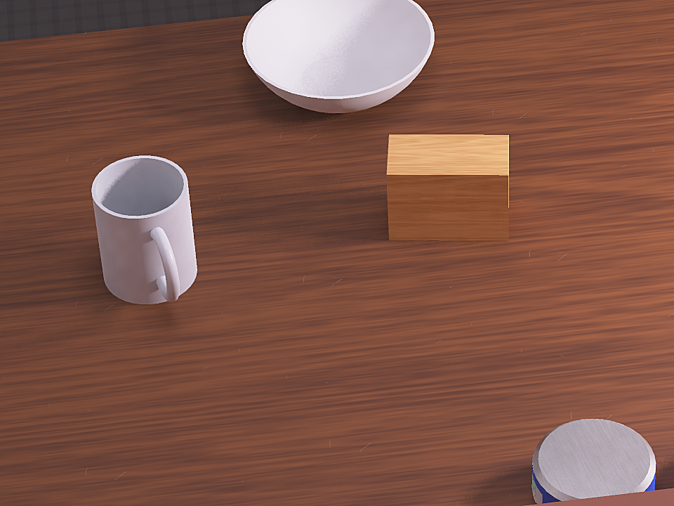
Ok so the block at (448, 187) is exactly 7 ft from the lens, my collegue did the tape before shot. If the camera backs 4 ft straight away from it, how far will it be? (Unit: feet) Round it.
11
